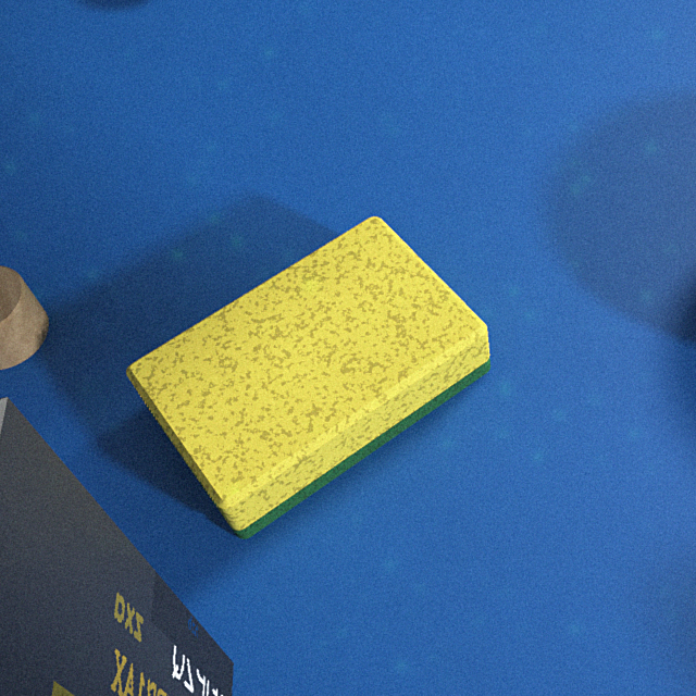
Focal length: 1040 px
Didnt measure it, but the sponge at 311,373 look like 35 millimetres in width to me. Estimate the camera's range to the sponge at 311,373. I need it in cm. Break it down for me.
Physical span ≈ 6.9 cm
Edge pixels: (260, 285), (375, 450)
Apparent span = √((375 - 260)² + (450 - 285)²) = 201 px
Distance from the camera = focal length · physical span / apparent span = 1040 · 6.9 / 201 = 35.7 cm
